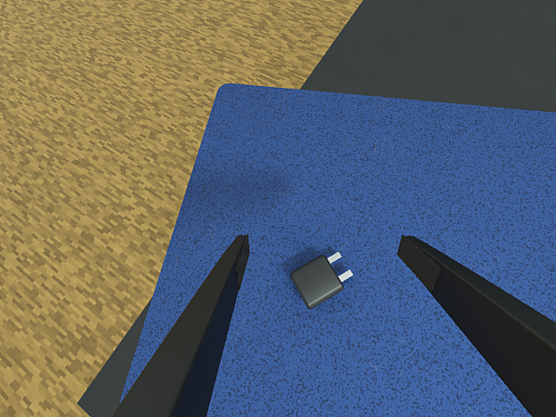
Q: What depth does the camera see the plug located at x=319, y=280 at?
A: 20.6 cm
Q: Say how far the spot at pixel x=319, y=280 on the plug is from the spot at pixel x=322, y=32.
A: 211.5 cm
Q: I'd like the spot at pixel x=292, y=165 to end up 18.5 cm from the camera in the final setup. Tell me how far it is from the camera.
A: 27.2 cm
